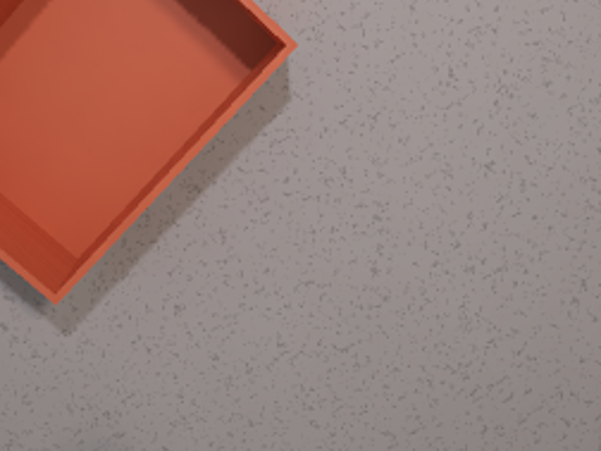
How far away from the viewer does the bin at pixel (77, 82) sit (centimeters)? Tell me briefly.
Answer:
The camera sees the bin at pixel (77, 82) at a depth of 42.6 centimeters.
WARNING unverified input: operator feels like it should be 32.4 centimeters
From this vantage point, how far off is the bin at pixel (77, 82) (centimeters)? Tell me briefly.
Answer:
The distance from the camera to the bin at pixel (77, 82) is 42.6 centimeters.
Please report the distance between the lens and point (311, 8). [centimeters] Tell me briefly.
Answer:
Measured from the camera, point (311, 8) is 43.2 centimeters away.
